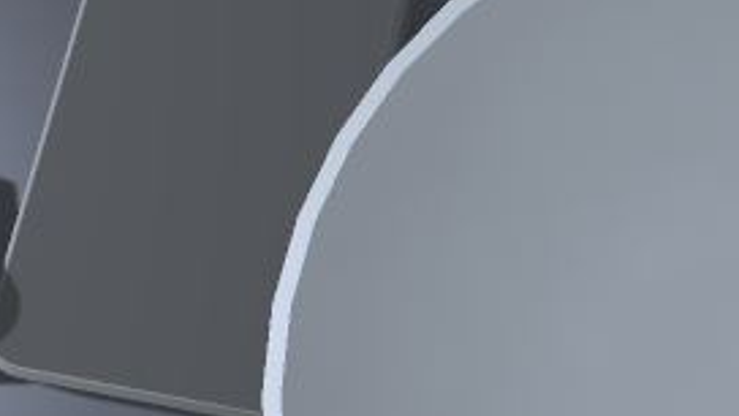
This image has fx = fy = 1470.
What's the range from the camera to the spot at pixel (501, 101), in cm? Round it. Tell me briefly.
That's 26 centimeters.
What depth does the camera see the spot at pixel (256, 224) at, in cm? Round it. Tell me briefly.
I'd say 29 centimeters.
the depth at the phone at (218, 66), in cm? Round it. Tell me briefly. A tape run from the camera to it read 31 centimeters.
31 centimeters from the camera.
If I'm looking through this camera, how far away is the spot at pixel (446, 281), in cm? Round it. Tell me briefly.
It's 27 centimeters away.
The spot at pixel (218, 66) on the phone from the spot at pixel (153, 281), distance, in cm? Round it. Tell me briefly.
It comes to 5 centimeters.
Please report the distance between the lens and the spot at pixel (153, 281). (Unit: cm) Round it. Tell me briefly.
30 centimeters from the camera.
